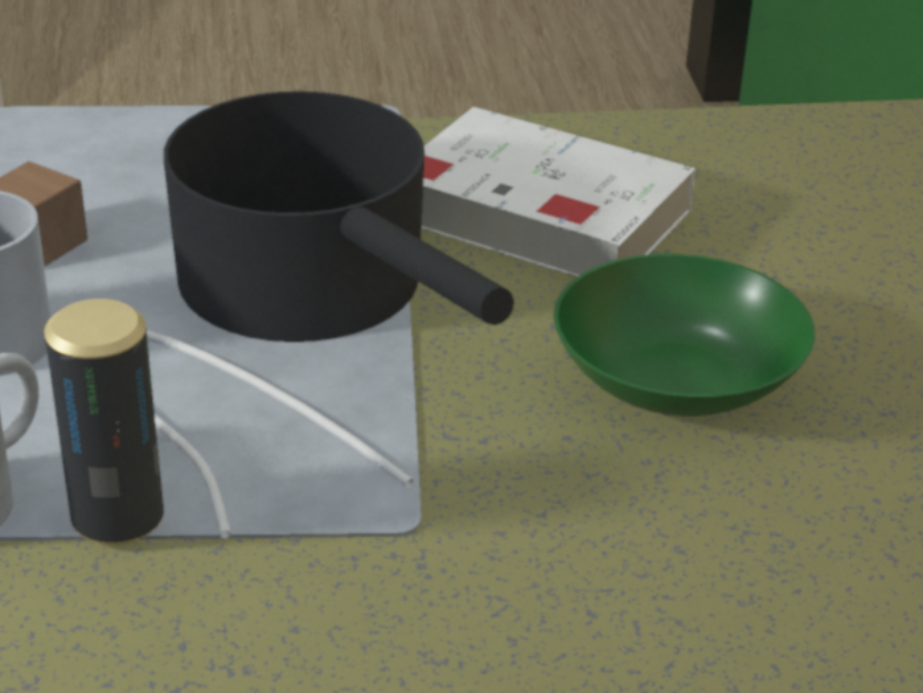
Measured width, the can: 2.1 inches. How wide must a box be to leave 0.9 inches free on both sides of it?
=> 3.9 inches
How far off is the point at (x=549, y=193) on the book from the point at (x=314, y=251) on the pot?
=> 8.6 inches
